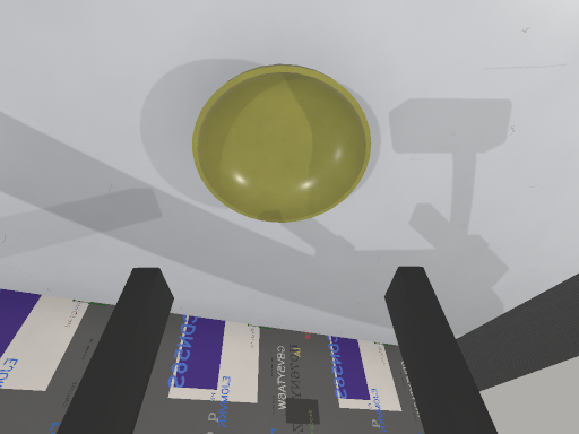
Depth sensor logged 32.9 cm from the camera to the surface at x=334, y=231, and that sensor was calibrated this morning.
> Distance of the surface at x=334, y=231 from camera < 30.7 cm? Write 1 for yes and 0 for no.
0
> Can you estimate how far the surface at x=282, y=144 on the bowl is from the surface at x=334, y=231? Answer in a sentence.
The surface at x=282, y=144 on the bowl and the surface at x=334, y=231 are 13 cm apart.
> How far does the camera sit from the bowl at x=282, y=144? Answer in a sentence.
The bowl at x=282, y=144 is at a depth of 24.3 cm.
